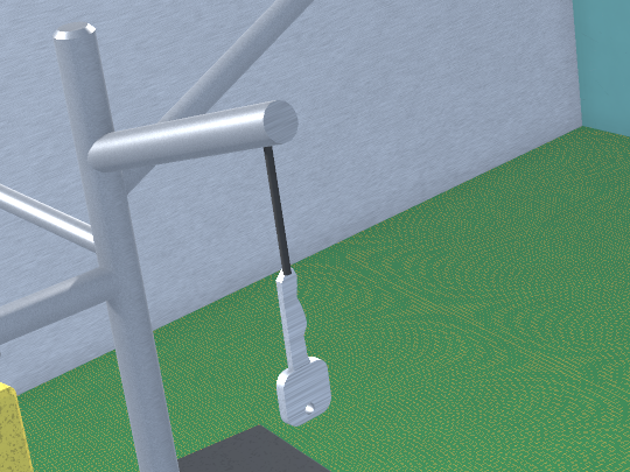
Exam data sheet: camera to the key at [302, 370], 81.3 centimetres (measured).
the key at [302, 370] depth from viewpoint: 81.3 centimetres
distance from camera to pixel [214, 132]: 78.3 centimetres
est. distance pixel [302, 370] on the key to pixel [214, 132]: 10.9 centimetres
